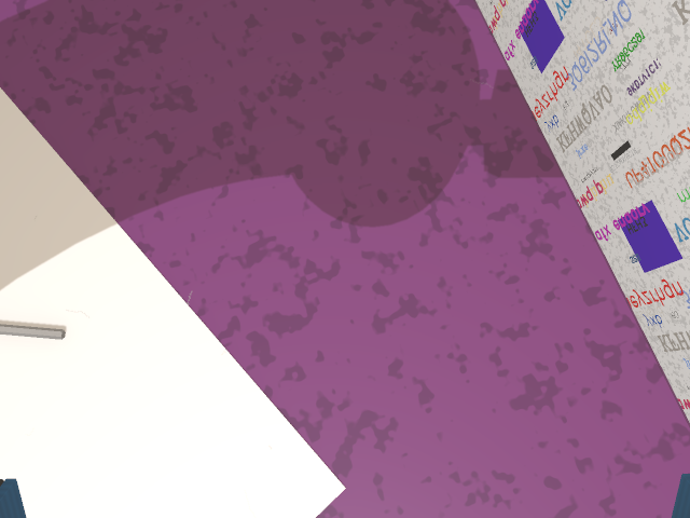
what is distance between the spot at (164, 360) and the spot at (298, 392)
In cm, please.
Roughly 5.7 centimeters in a straight line.
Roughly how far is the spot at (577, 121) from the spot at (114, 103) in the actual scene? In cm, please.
Straight line: 53.2 centimeters.
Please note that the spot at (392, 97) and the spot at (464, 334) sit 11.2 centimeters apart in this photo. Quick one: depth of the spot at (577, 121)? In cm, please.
It's 65.1 centimeters away.
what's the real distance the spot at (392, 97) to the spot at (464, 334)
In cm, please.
I get 11.2 centimeters.
